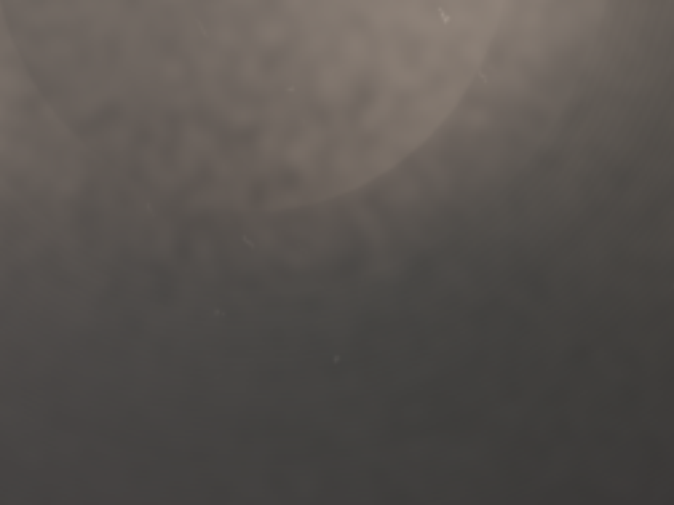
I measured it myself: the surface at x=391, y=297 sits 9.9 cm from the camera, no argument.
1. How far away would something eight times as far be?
79.2 cm.
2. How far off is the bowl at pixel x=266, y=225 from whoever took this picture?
Roughly 9.8 cm.
